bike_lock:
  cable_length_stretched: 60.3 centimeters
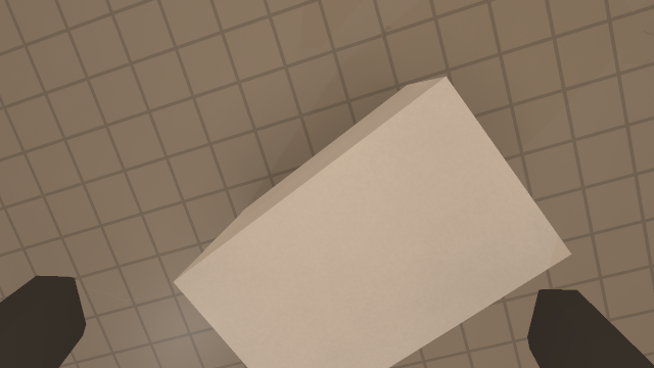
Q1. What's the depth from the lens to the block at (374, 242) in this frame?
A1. 9.4 centimeters

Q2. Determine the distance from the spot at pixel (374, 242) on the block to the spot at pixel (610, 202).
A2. 11.4 centimeters

